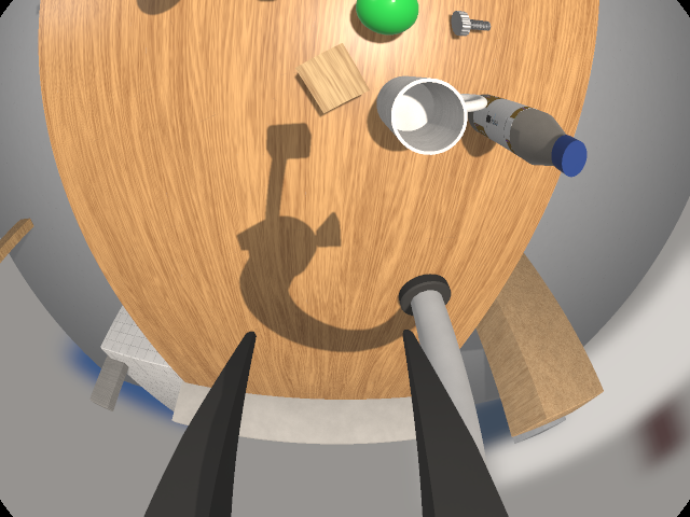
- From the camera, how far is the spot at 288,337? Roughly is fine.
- 0.51 m
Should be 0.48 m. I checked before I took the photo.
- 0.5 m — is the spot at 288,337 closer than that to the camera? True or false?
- true
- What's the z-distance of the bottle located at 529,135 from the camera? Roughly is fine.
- 0.15 m
